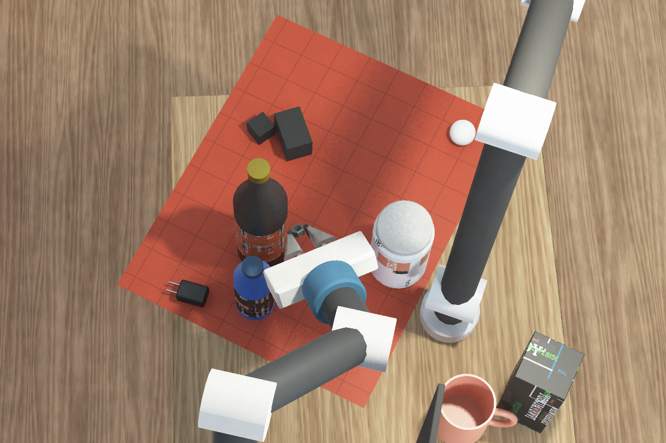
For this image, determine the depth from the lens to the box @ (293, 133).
About 2.16 metres

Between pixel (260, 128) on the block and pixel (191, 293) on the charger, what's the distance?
About 0.28 metres

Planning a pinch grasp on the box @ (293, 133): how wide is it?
About 0.05 metres

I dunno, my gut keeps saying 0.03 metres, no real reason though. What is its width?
About 0.05 metres

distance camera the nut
About 1.85 metres

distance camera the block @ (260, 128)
About 2.18 metres

